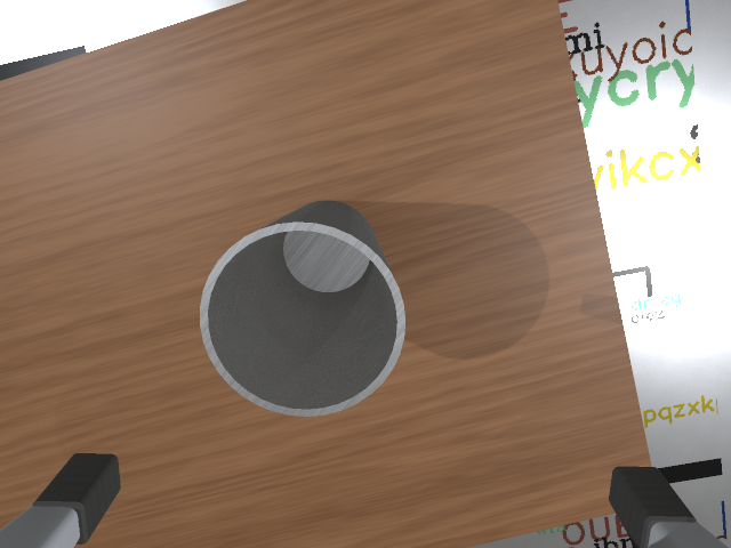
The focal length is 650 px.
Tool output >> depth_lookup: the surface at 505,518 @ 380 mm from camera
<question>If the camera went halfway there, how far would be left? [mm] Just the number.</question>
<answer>190</answer>
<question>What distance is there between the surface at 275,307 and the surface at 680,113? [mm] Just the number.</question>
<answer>217</answer>
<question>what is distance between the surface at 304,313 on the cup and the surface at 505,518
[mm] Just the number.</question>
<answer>180</answer>
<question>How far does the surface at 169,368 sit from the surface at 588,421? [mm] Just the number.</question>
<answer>235</answer>
